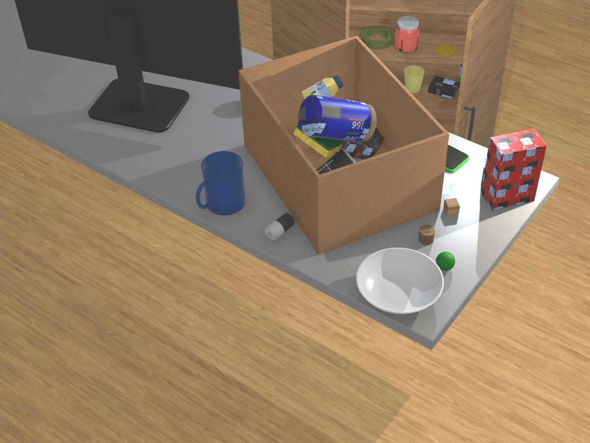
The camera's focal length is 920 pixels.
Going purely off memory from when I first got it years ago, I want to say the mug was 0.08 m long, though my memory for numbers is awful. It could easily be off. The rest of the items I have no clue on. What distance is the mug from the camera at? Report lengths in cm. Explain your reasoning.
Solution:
True size ~ 14.0 cm
Endpoints: (220, 151), (220, 214)
Apparent size = 214 - 151 = 63 px
Distance from the camera = focal length * true size / apparent size = 920 * 14.0 / 63 = 204.4 cm
